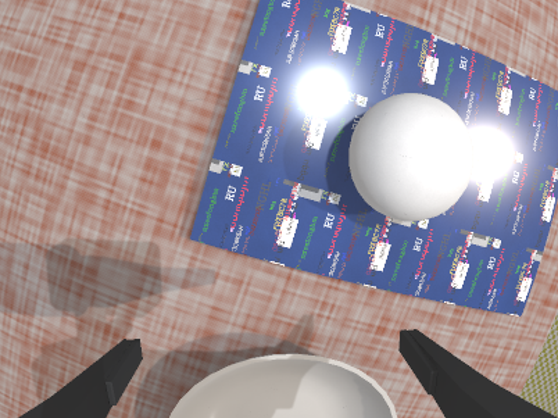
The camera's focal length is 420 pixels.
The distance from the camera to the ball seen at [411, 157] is 178 mm.
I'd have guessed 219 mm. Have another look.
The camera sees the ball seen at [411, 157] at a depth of 178 mm.
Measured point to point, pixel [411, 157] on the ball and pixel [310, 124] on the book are 76 mm apart.
